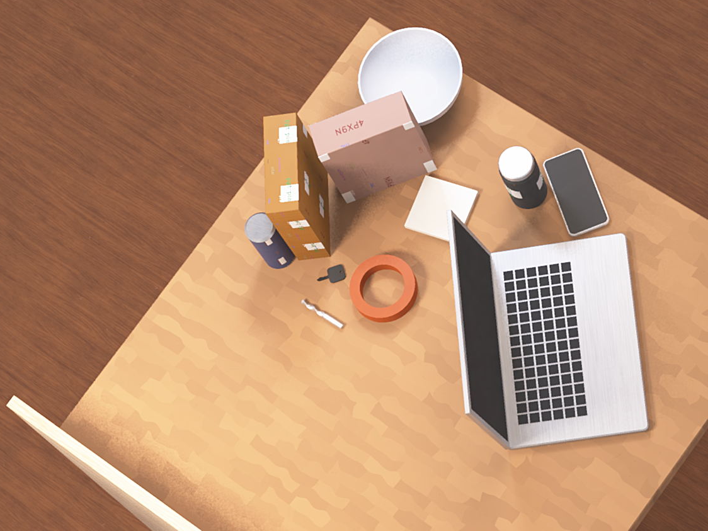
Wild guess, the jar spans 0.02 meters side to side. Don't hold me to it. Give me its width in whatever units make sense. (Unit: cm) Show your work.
Distance ≈ 422.9 cm
Edge pixels: (505, 185), (539, 169)
Apparent size = √((539 − 505)² + (185 − 169)²) = 38 px
Focal length ≈ 2630 px
Real size = distance × apparent size ÷ focal length = 422.9 × 38 ÷ 2630 = 6.1 cm
